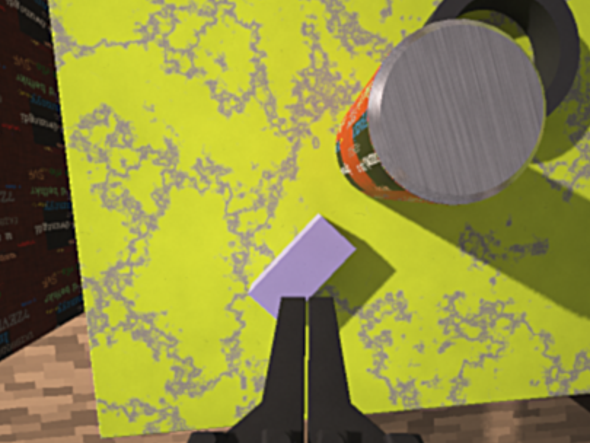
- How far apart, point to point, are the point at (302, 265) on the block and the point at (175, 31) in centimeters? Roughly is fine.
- 18 centimeters
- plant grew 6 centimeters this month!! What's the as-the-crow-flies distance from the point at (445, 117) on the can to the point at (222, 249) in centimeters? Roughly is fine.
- 17 centimeters
